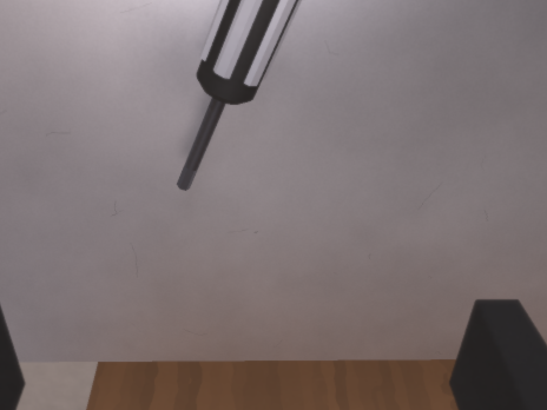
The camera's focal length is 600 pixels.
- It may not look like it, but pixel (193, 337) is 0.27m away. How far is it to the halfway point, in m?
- 0.135m
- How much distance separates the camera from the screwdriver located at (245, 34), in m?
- 0.167m
